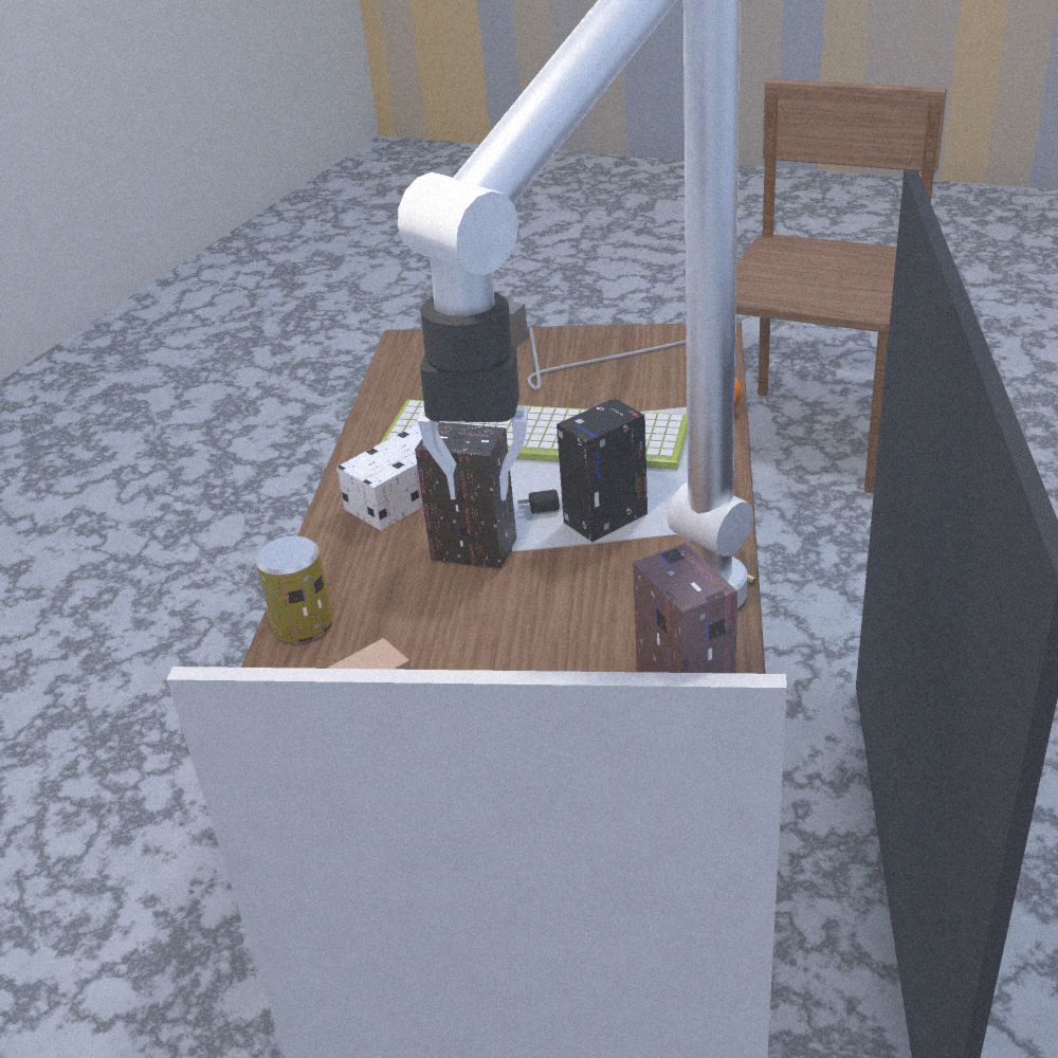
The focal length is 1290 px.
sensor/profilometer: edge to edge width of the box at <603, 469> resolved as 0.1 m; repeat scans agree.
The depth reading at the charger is 1.5 m.
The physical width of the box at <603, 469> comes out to 0.1 m.
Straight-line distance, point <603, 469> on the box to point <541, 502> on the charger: 0.1 m.
